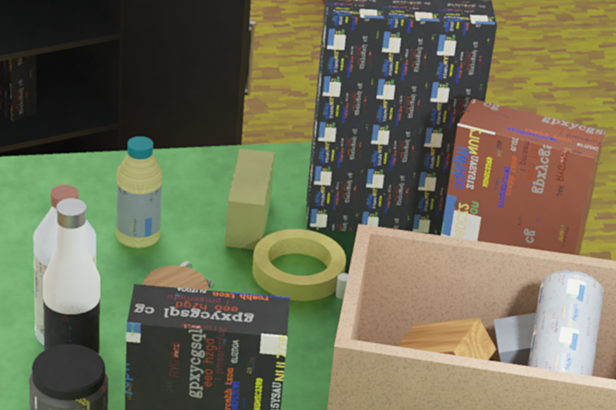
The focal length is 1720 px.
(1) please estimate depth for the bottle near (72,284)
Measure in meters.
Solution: 1.78 m
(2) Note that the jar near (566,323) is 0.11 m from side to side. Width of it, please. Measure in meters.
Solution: 0.11 m
